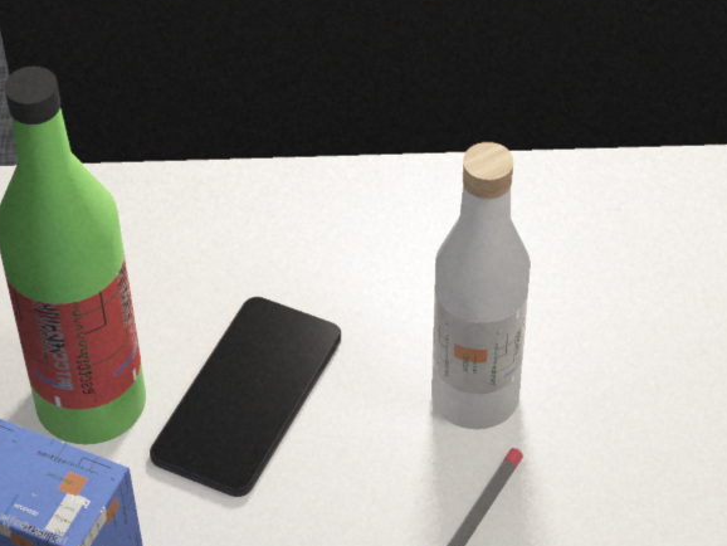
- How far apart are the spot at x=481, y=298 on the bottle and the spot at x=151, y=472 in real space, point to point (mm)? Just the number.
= 258
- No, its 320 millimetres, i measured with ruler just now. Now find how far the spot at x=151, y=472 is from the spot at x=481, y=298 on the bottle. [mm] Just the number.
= 320
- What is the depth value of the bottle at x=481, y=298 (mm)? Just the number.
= 1591
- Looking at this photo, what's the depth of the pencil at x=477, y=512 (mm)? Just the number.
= 1656
